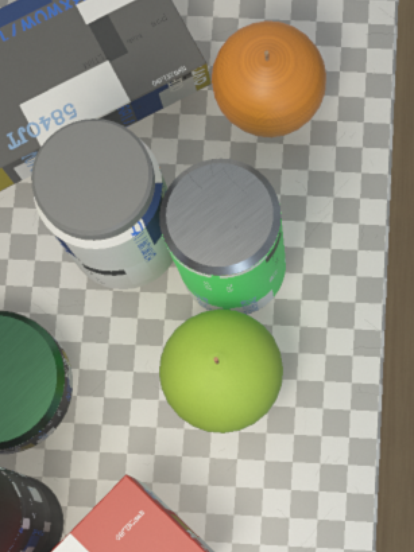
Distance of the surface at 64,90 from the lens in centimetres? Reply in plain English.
Seen from the camera, the surface at 64,90 lies at a depth of 81.7 centimetres.
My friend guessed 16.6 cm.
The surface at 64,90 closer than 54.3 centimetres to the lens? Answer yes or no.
no
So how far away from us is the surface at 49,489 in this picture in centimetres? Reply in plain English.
Along the camera's viewing axis, the surface at 49,489 is 79.1 centimetres out.
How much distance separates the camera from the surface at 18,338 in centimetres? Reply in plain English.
The depth of the surface at 18,338 is 78.6 centimetres.
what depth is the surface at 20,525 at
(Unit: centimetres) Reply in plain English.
The camera is separated from the surface at 20,525 by 68.1 centimetres.
